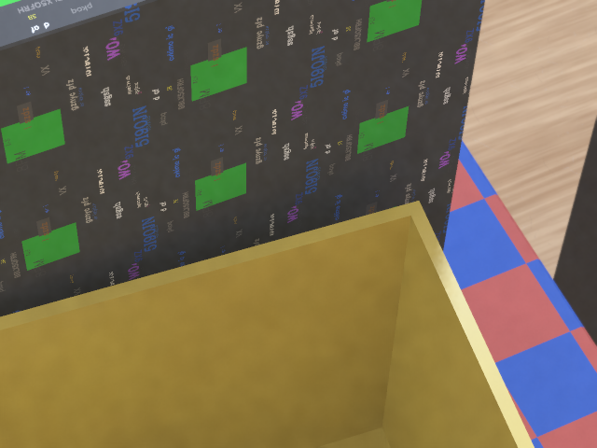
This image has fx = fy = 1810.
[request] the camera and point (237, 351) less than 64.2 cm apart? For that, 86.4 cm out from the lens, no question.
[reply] no
